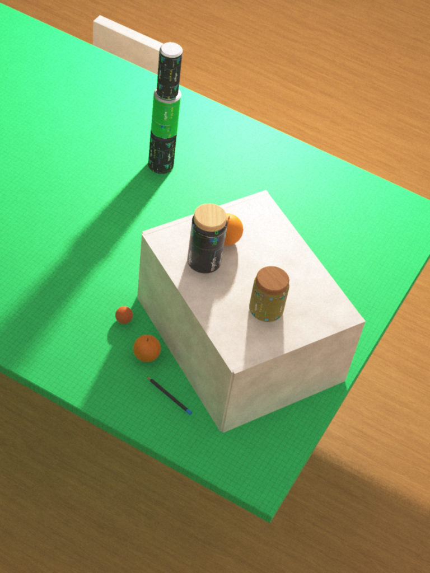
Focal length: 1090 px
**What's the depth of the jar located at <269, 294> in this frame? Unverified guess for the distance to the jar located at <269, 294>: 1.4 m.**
2.16 m

